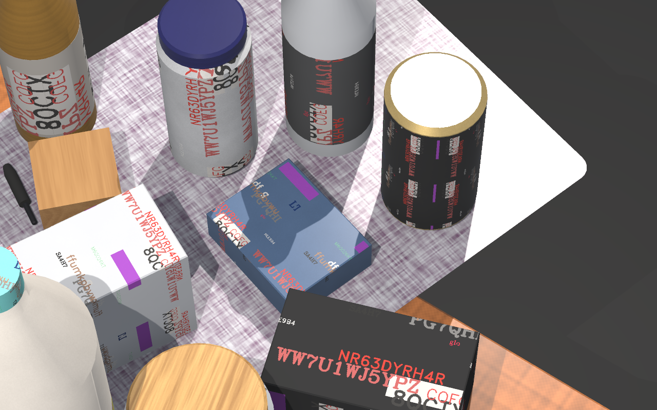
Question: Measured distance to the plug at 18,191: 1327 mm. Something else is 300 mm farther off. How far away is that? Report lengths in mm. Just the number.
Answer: 1627

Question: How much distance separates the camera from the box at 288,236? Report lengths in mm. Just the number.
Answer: 1283

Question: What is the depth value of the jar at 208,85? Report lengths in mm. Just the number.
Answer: 1242

